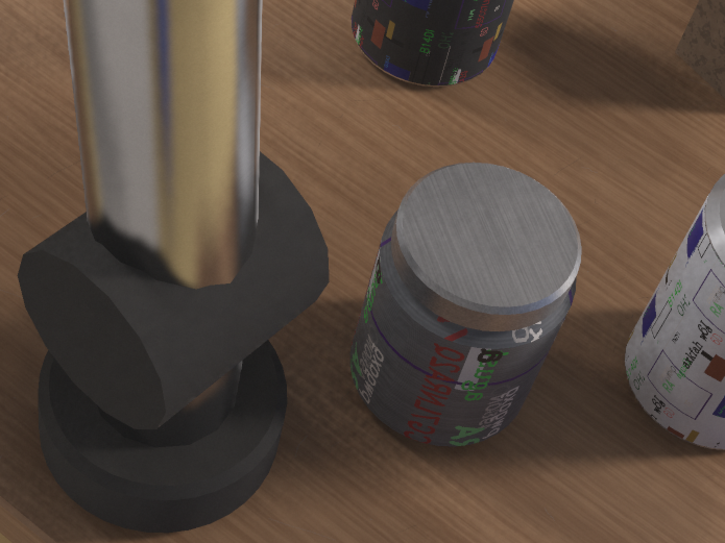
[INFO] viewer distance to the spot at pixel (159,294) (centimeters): 47.4
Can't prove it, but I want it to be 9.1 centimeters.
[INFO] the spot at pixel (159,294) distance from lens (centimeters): 47.4
